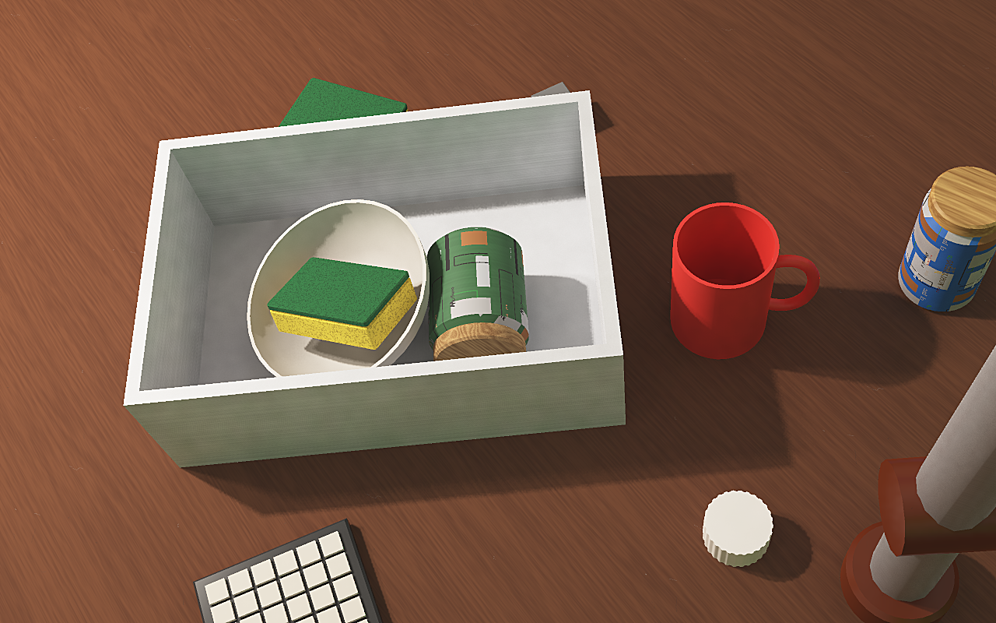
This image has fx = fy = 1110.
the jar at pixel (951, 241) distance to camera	85.4 cm
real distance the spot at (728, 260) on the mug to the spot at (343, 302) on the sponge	32.9 cm
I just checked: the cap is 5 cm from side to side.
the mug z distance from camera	96 cm
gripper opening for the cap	5 cm
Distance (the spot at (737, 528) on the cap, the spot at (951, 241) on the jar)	27.8 cm
